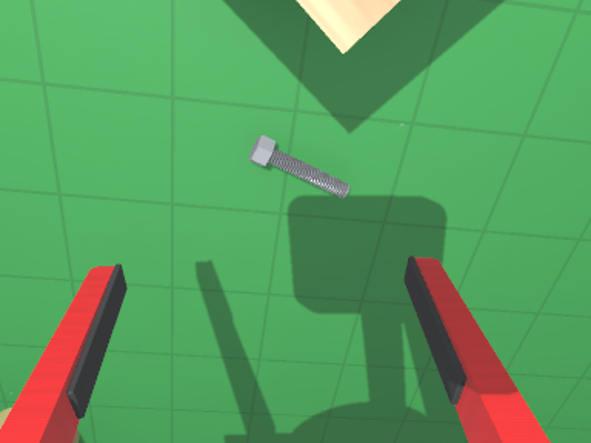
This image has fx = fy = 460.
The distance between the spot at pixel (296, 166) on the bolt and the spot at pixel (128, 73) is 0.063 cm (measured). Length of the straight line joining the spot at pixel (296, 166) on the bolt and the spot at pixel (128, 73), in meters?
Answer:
About 0.063 meters, going by the photo. Is 0.063 cm a typo?
